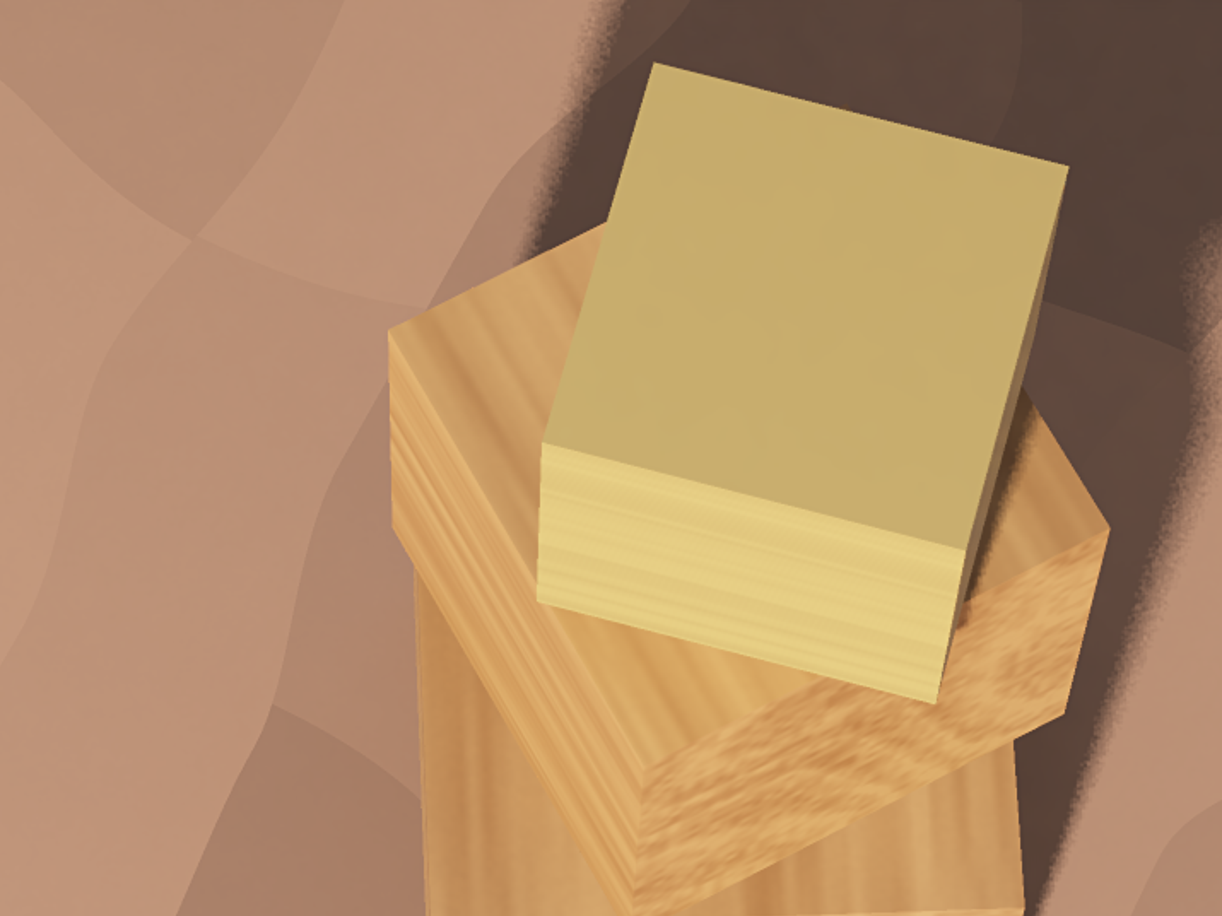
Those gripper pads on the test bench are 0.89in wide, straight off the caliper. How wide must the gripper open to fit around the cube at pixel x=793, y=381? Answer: Approximately 1.2in.
